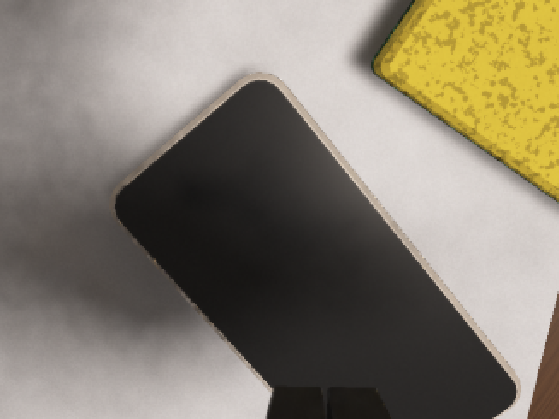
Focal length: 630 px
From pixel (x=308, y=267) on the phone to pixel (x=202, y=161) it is 2 inches.
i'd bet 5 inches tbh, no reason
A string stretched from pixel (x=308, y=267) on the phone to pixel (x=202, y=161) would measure 2 inches.
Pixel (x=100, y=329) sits 8 inches from the camera.
